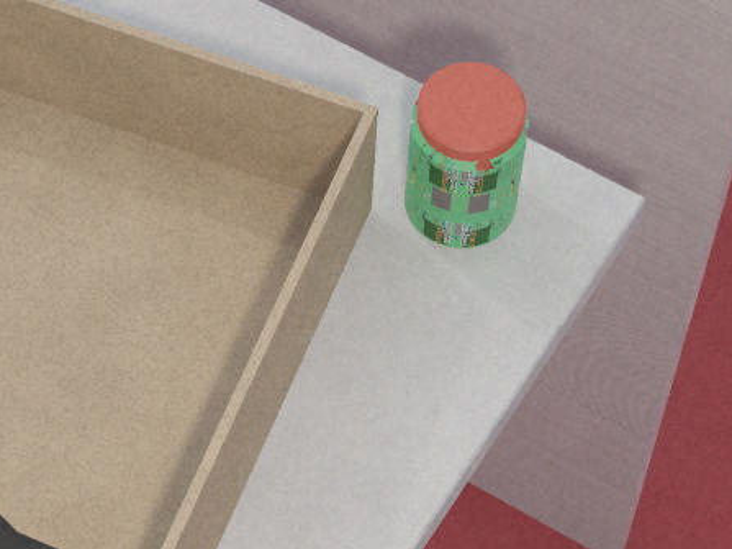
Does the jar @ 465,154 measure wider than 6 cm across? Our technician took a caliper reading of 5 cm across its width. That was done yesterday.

No.

